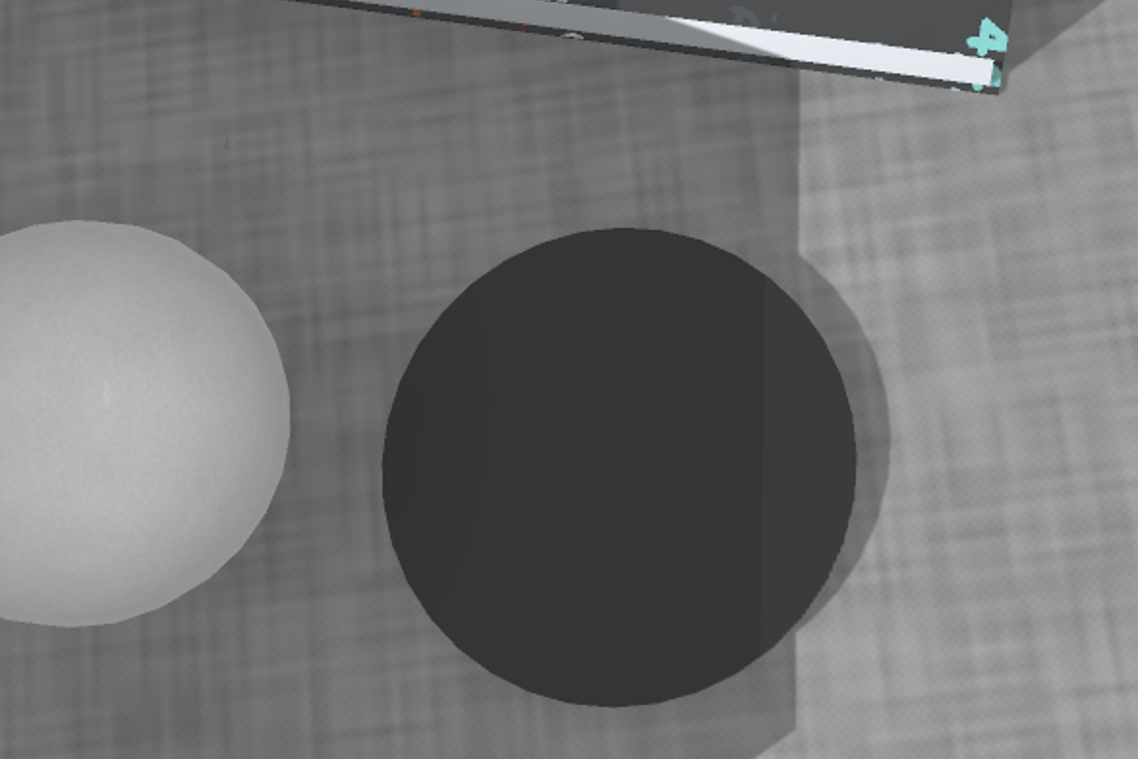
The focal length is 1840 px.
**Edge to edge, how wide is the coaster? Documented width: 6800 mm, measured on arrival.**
About 92 mm, going by the photo. Is 6800 mm a typo?

